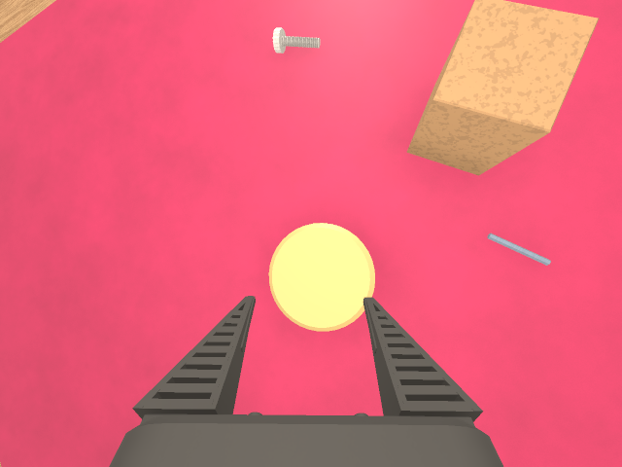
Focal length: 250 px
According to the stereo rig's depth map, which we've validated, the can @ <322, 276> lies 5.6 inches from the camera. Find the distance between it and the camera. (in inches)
5.6 inches

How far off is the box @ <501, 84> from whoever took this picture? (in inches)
roughly 3.9 inches

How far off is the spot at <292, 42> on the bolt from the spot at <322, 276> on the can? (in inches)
roughly 6.4 inches

